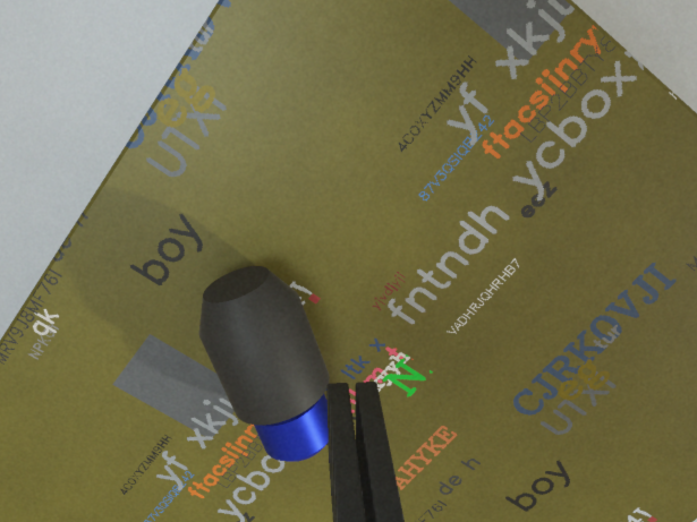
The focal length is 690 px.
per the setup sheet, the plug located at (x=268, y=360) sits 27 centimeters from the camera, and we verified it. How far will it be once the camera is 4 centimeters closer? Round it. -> Going by the figure you gave, it's 23 centimeters.
